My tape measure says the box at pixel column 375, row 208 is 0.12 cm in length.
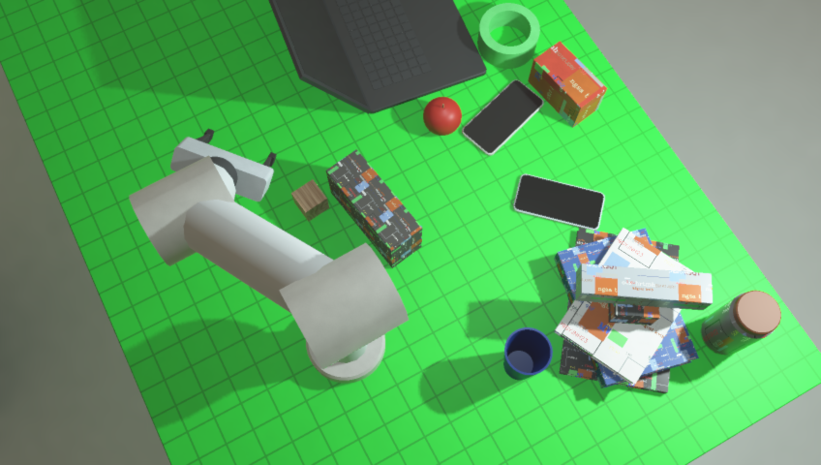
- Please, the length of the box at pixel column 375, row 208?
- About 18.8 cm, going by the photo. Is 0.12 cm a typo?
